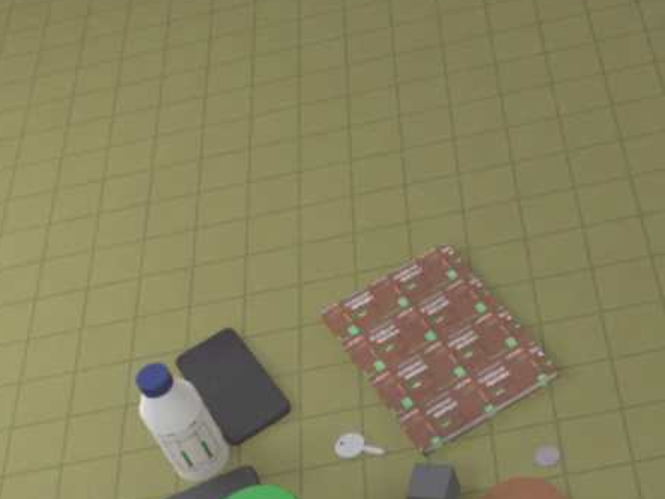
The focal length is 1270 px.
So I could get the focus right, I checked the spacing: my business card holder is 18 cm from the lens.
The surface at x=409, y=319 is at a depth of 124.7 cm.
